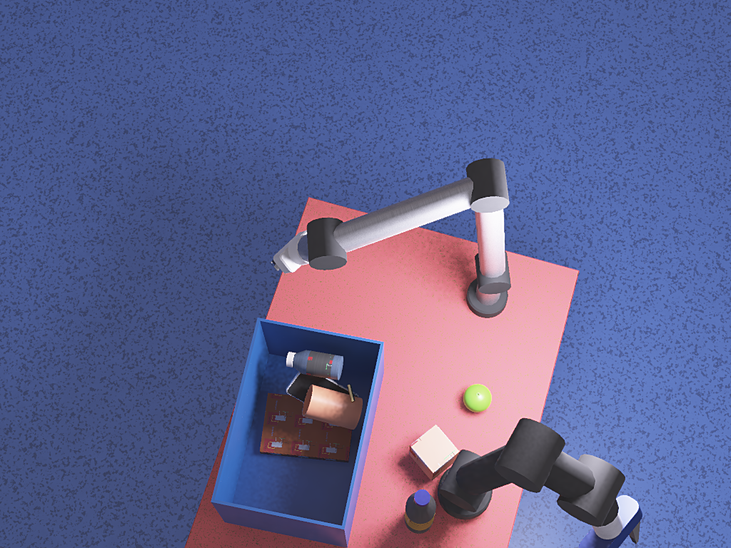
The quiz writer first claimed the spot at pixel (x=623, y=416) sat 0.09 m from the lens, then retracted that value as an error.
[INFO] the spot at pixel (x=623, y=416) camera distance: 3.36 m
